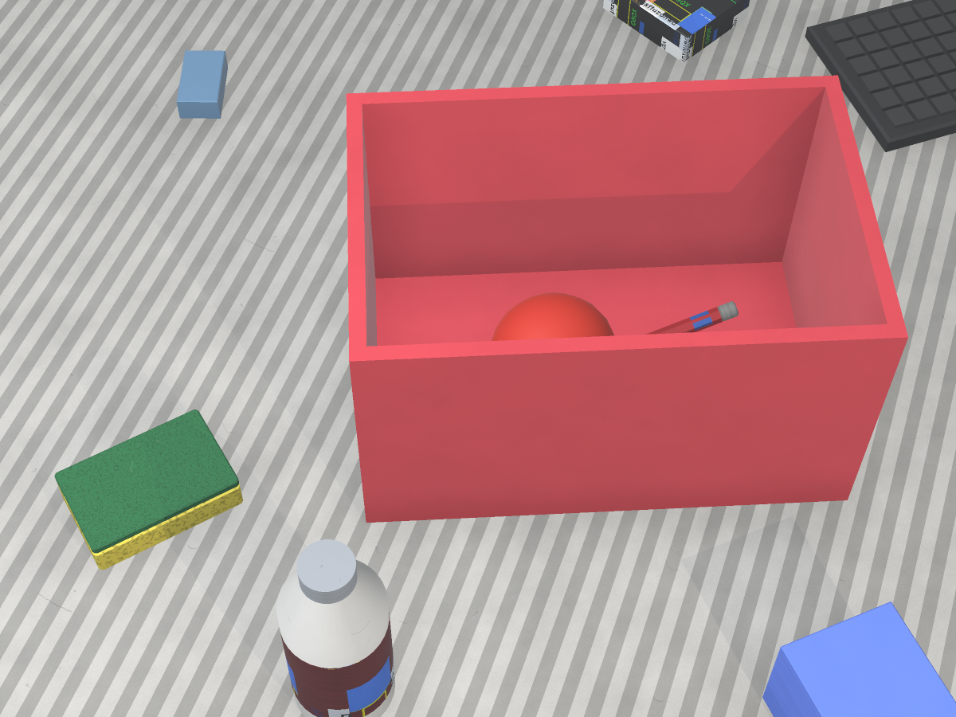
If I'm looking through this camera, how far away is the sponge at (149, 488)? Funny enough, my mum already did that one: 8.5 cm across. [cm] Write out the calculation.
True size = 8.5 cm (given)
Edge pixels: (127, 440), (173, 535)
Apparent size = √((173 − 127)² + (535 − 440)²) = 106 px
Focal length ≈ 1590 px
Distance from the camera = focal length × true size ÷ apparent size = 1590 × 8.5 ÷ 106 = 127.5 cm
